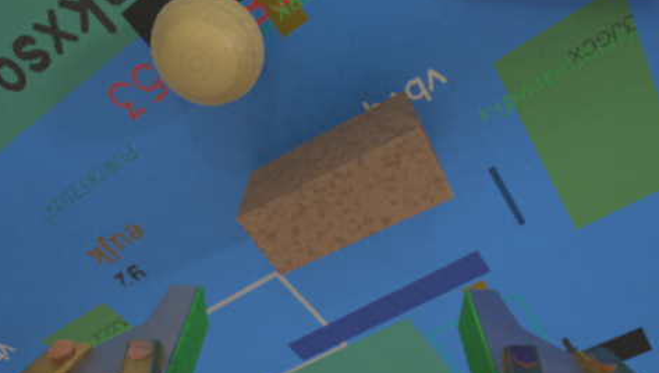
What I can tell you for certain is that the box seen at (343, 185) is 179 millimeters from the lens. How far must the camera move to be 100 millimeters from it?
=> It works out to 79 millimeters.
